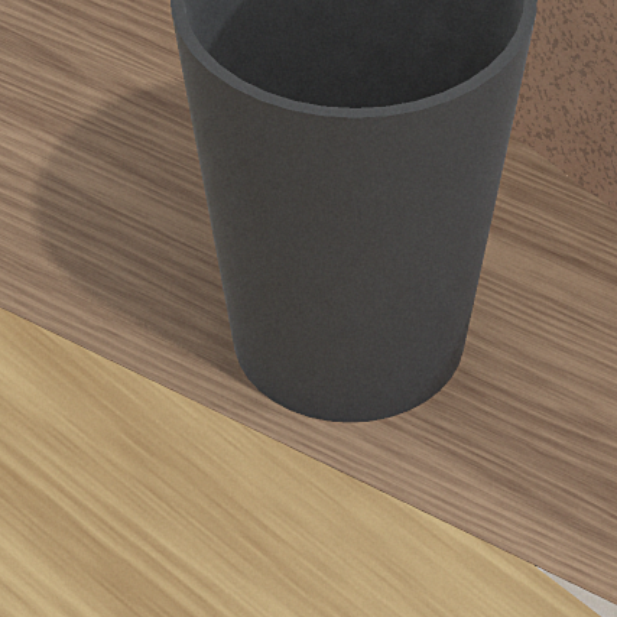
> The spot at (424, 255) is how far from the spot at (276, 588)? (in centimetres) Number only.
86.3
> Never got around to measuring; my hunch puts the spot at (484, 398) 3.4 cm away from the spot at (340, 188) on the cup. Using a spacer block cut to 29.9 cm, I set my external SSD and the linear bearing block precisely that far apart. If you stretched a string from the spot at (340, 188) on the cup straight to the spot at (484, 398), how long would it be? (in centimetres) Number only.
9.8
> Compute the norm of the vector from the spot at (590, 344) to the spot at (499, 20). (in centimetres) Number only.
9.9
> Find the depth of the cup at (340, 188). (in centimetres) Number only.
70.4
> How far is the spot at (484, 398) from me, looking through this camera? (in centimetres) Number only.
78.1
